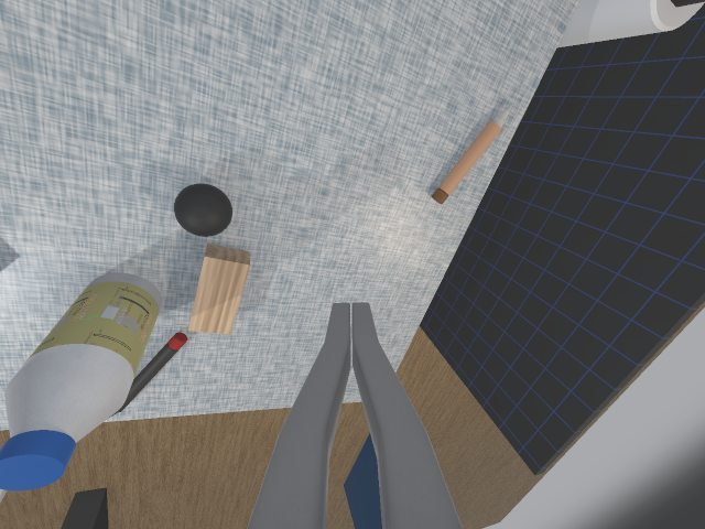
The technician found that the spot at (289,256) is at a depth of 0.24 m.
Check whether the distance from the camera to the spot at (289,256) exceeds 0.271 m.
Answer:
No.
